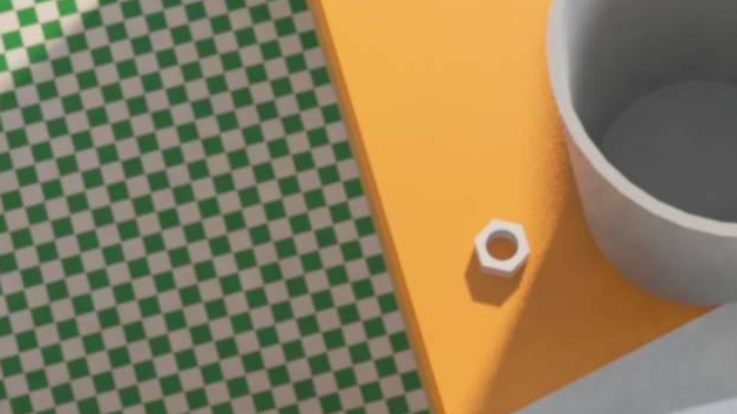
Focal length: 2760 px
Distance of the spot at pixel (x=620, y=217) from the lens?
64.8 centimeters
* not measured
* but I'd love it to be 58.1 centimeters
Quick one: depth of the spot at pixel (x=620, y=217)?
64.8 centimeters
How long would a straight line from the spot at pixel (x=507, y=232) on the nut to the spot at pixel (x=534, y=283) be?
1.5 centimeters
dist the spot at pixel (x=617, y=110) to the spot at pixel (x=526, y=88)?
2.7 centimeters
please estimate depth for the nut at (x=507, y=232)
72.1 centimeters
